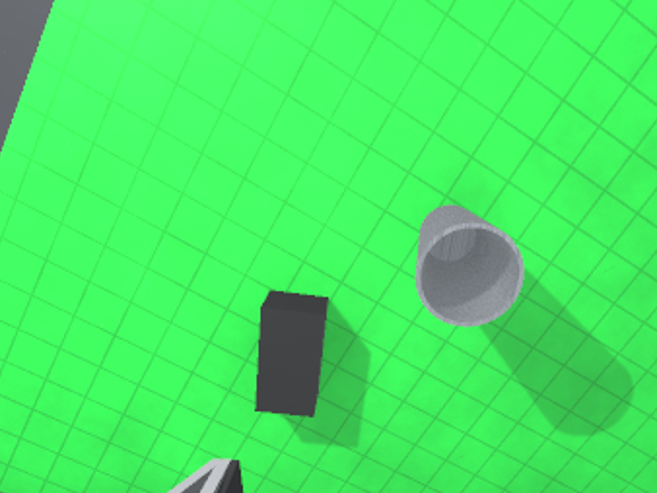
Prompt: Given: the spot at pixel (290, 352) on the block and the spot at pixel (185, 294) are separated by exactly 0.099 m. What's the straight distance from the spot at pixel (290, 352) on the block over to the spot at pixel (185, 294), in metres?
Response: Measured in 3D, the distance from the spot at pixel (290, 352) on the block to the spot at pixel (185, 294) is 0.099 m.

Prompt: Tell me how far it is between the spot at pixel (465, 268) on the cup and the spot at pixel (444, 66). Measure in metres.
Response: A string stretched from the spot at pixel (465, 268) on the cup to the spot at pixel (444, 66) would measure 0.141 m.

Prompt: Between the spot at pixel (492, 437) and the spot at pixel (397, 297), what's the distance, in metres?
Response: The 3D distance between the spot at pixel (492, 437) and the spot at pixel (397, 297) comes to 0.161 m.

